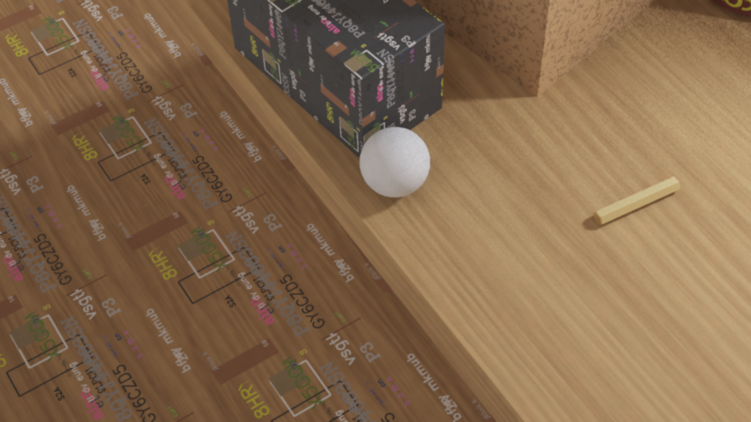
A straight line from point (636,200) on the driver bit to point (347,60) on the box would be 0.18 meters long.
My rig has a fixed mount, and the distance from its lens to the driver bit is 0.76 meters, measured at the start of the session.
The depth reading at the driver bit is 0.76 meters.
